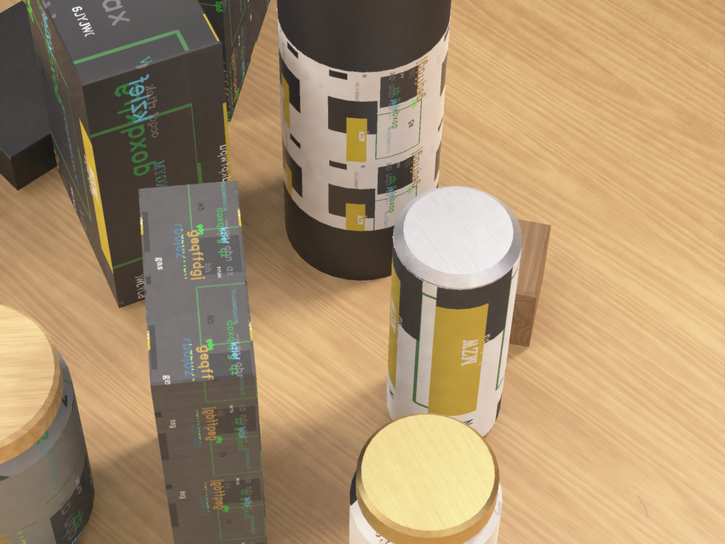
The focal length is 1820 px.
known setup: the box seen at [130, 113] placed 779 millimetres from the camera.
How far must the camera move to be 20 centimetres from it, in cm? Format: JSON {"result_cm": 57.9}
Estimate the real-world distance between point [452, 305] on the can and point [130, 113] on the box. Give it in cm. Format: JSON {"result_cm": 16.3}
